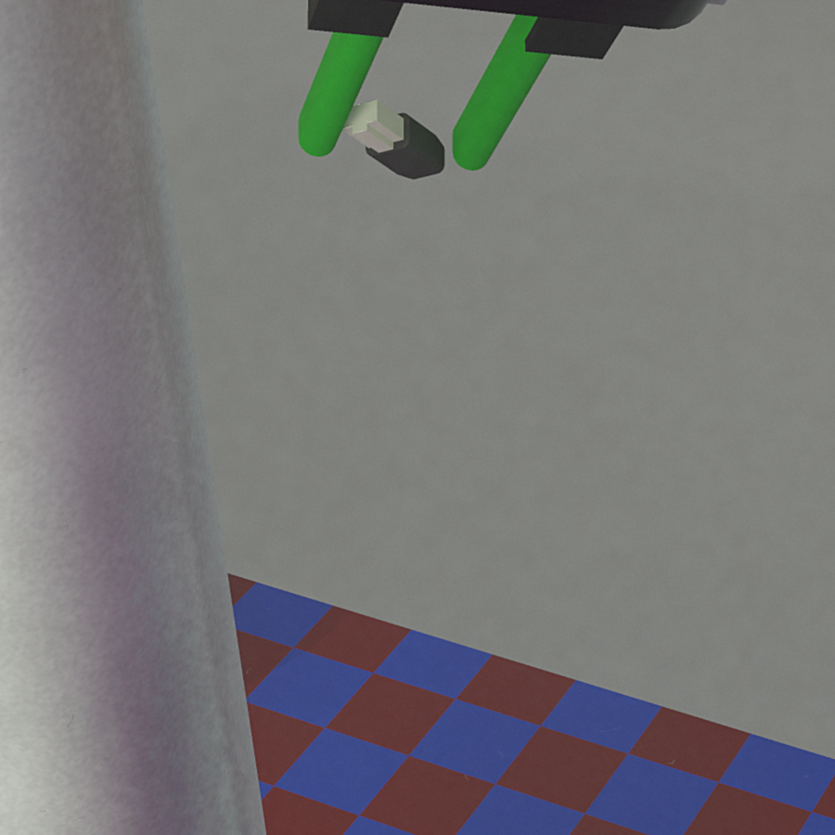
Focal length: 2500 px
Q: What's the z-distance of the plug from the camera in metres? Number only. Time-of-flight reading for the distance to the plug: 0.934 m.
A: 0.934
